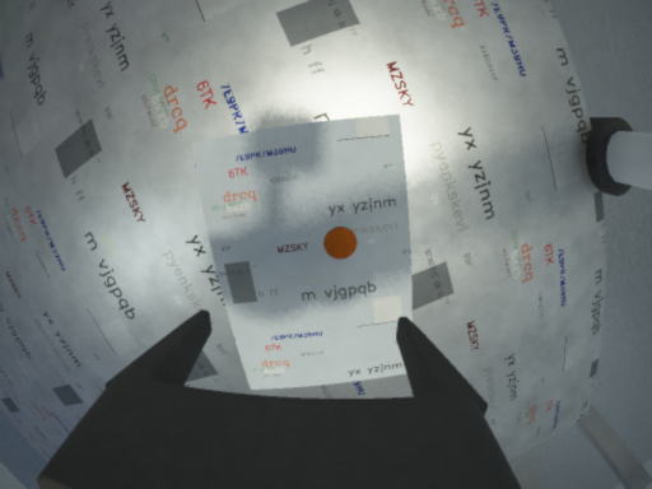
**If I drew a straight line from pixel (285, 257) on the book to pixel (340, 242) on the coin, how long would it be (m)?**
0.045 m

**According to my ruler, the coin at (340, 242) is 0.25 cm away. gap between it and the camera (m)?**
Roughly 0.246 m. The 0.25 cm figure must have the wrong number or unit.

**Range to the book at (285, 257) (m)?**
0.251 m

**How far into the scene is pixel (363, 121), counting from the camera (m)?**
0.222 m

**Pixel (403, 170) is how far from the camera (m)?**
0.232 m

